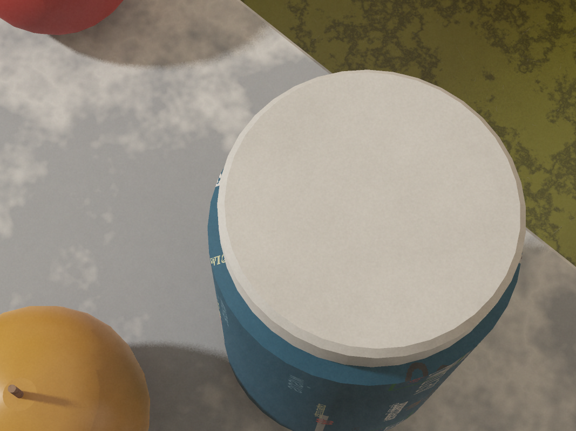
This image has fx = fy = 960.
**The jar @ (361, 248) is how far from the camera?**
25 centimetres

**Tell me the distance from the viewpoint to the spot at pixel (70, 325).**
32.4 centimetres

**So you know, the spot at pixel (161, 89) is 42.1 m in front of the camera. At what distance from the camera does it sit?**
It looks closer to 42.1 centimetres, so I'd double-check that 42.1 m.

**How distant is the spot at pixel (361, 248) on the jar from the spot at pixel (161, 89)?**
19.7 centimetres

